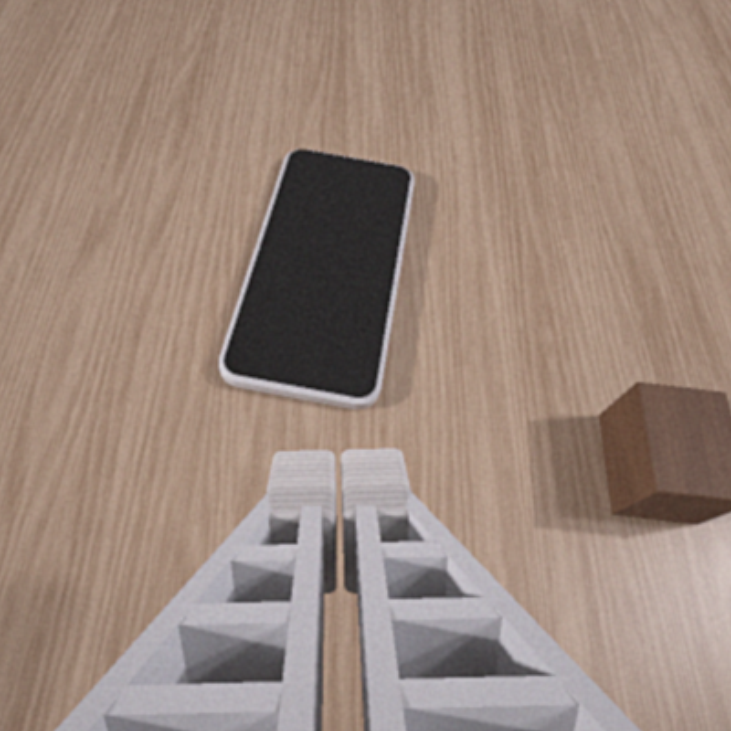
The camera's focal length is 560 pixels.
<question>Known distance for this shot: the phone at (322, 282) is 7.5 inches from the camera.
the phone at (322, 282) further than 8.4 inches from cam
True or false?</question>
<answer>false</answer>
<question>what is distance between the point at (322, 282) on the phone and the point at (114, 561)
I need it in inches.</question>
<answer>4.2</answer>
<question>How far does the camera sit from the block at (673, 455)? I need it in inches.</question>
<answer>6</answer>
